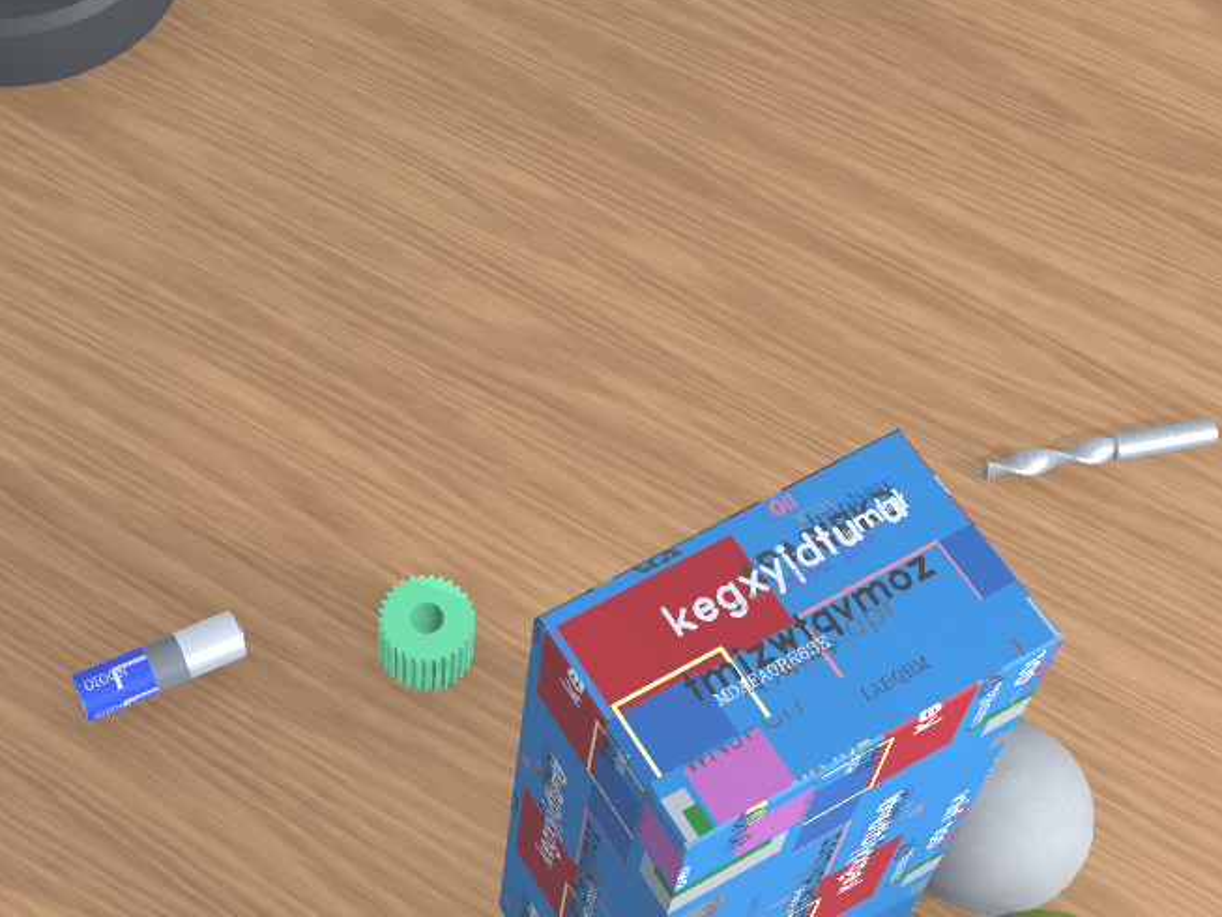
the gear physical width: 2.7 centimetres
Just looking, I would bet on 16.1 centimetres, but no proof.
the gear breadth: 2.7 centimetres
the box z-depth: 50 centimetres
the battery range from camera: 69.5 centimetres
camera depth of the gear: 70.5 centimetres
